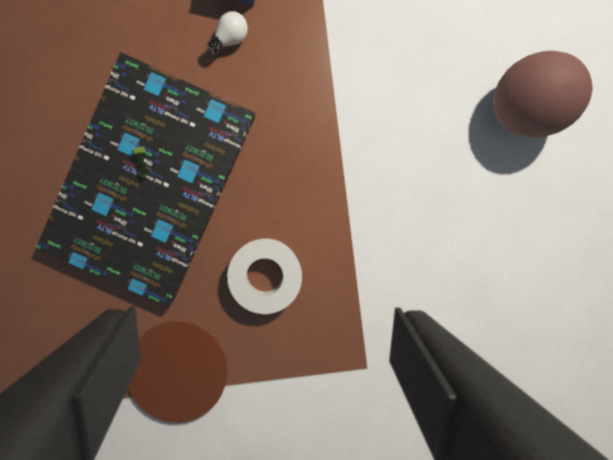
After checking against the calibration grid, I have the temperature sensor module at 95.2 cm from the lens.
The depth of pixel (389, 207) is 38.1 cm.
